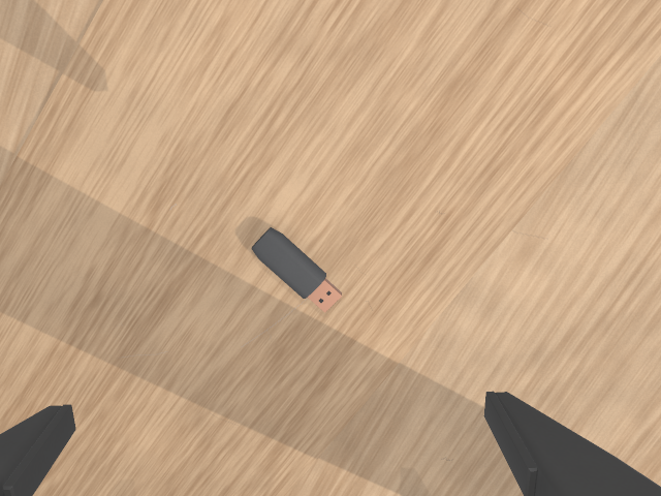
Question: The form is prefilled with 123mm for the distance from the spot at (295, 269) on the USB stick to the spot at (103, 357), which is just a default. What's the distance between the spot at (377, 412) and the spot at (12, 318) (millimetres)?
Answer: 190

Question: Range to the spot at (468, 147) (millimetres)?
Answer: 248

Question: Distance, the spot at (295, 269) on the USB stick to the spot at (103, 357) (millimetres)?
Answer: 112

